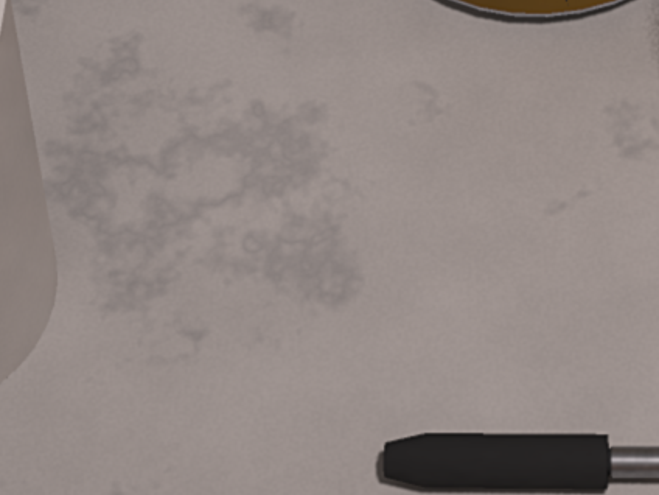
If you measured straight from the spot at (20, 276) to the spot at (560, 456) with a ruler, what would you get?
9.8 centimeters

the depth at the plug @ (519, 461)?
48.5 centimeters

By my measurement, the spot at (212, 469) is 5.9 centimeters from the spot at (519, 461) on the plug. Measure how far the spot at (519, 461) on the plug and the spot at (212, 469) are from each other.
5.9 centimeters

